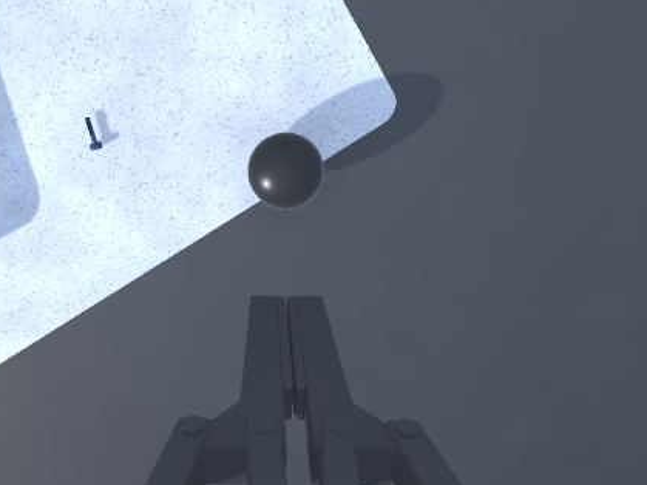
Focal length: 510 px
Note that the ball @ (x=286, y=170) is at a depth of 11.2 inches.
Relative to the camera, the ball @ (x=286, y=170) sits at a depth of 11.2 inches.
